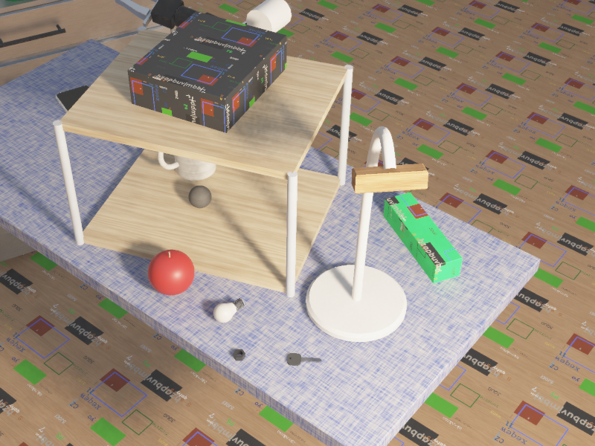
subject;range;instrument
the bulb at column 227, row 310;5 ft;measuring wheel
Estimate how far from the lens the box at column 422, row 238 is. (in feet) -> Approximately 5 ft
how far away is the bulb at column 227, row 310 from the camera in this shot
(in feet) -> 5 ft
